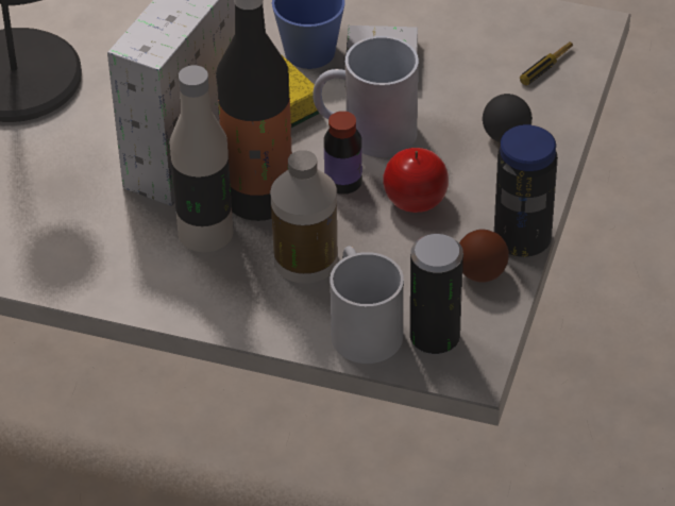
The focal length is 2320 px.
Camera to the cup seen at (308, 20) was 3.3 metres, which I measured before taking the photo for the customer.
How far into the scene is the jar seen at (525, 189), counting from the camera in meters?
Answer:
2.9
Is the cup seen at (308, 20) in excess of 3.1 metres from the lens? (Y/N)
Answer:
Y
